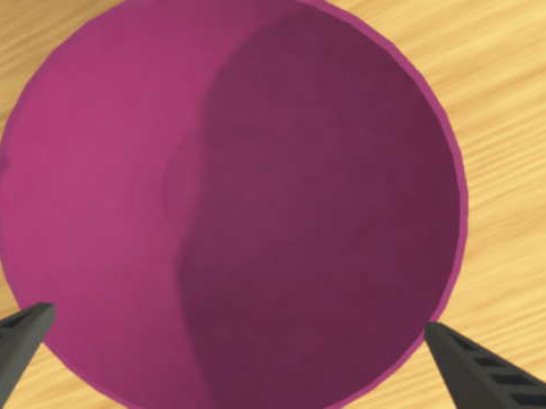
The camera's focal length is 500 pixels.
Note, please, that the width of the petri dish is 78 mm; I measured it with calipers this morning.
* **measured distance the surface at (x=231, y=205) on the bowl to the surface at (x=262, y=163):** 25 mm
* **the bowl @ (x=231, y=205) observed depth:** 238 mm
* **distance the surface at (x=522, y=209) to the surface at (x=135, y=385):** 195 mm
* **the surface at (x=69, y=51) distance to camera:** 165 mm
